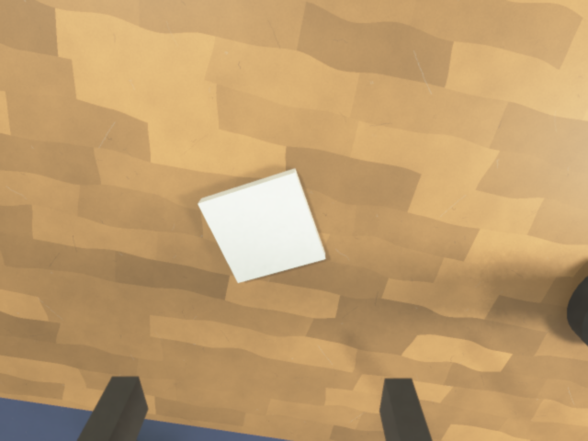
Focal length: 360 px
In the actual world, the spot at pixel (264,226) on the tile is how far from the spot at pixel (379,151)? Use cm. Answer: 8.9 centimeters
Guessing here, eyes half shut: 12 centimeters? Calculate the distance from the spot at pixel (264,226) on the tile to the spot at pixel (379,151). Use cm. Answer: 8.9 centimeters
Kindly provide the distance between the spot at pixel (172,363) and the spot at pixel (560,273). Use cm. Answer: 31.8 centimeters
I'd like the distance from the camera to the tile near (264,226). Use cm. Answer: 23.7 centimeters
